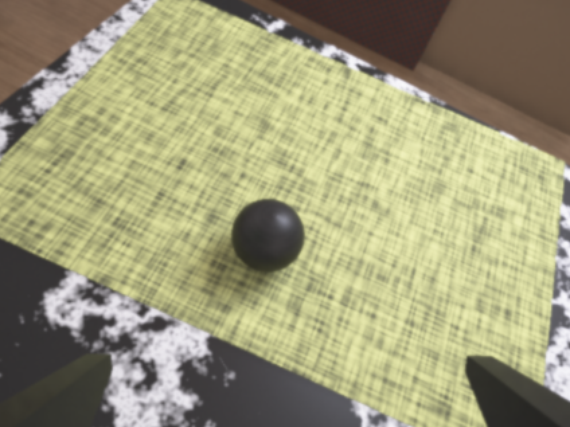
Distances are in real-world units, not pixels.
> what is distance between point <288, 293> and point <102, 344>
Around 141 mm.
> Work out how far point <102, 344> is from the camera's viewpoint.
About 345 mm.
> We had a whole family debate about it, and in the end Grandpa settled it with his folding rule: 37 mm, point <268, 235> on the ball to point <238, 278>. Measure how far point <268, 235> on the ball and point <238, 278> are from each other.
It comes to 37 mm.
